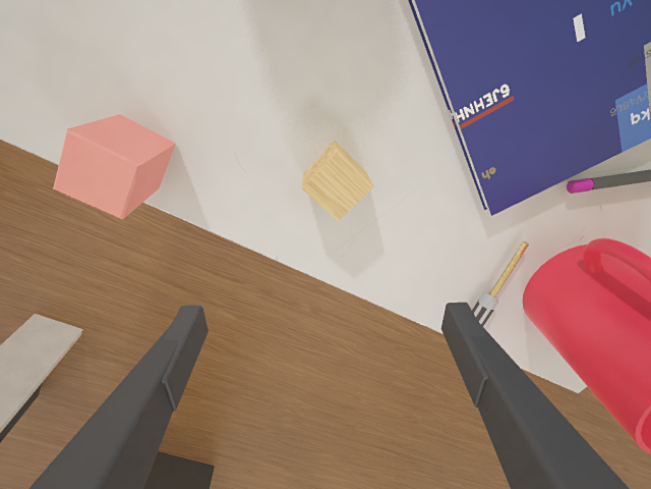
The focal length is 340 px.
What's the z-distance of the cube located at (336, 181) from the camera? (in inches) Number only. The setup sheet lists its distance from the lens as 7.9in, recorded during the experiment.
7.9
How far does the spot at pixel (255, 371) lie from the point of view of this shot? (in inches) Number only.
55.2
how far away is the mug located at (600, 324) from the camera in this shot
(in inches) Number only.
8.5
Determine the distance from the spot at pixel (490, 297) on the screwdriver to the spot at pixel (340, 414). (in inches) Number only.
58.2
